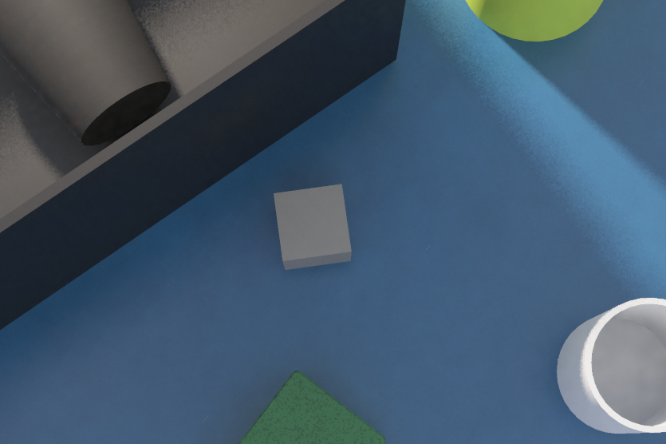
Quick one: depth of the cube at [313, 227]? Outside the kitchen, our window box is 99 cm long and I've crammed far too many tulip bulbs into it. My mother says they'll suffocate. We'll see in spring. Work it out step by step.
Real size ≈ 3.7 cm
Opposite edges: (278, 231), (346, 222)
Size in pixels = √((346 - 278)² + (231 - 222)²) = 69 px
Focal length ≈ 1320 px
Depth = focal length · real size / size in pixels = 1320 · 3.7 / 69 = 70.8 cm
